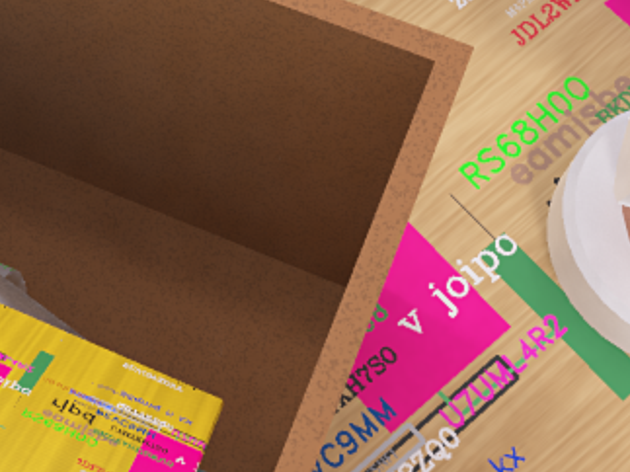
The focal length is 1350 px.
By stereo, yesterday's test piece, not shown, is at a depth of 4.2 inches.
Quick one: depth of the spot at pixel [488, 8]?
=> 26.3 inches.
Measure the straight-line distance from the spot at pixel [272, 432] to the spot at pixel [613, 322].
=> 5.9 inches.
